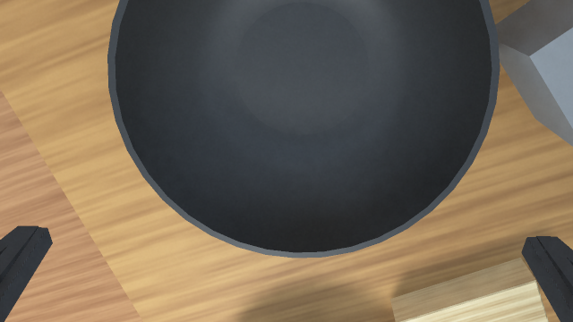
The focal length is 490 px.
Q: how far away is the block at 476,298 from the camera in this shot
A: 10.1 in
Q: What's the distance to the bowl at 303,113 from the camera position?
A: 9.4 in
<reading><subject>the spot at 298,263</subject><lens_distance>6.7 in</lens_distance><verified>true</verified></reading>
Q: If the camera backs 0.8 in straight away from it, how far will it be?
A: 7.5 in
